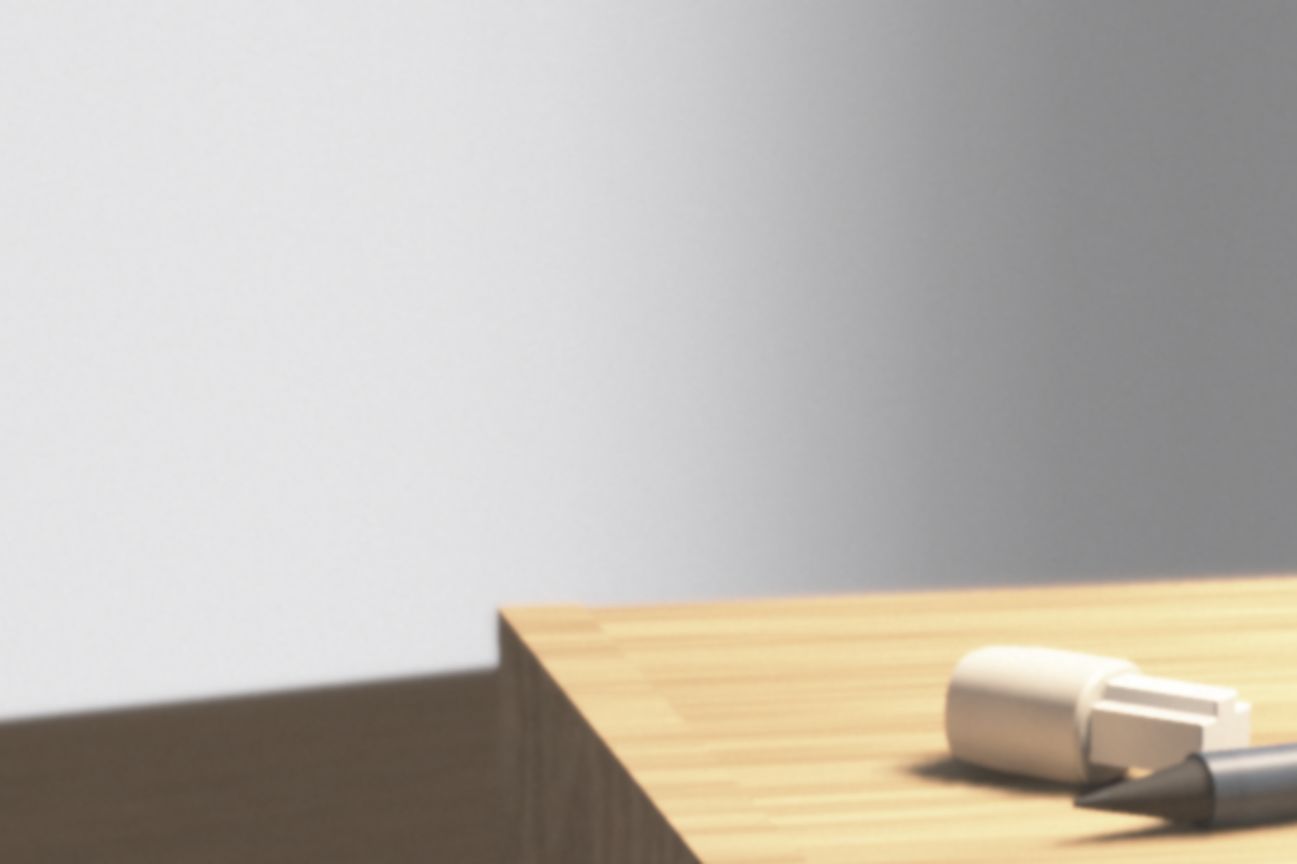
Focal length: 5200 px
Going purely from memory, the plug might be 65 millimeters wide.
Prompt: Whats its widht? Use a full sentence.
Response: Width-wise, the plug comes in at 15 millimeters.

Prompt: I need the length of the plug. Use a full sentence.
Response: The overall length of the plug works out to 36 millimeters.

